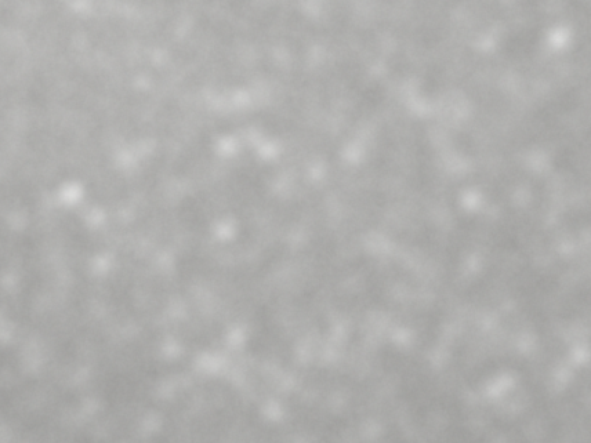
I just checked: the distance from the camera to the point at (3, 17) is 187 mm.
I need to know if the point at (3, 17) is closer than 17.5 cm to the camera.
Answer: no
